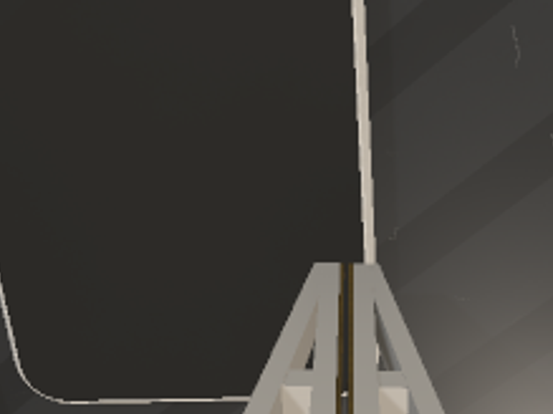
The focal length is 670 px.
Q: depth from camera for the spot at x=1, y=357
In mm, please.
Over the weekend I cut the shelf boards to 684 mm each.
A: 159
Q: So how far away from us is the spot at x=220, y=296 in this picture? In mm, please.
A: 136
